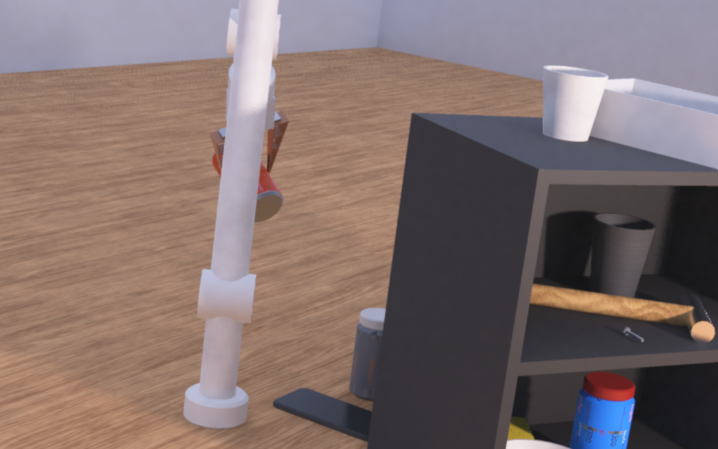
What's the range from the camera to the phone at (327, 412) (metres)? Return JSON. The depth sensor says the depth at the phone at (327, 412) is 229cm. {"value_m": 2.29}
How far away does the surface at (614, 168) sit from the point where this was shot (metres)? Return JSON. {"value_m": 1.81}
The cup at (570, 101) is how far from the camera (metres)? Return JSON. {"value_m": 1.96}
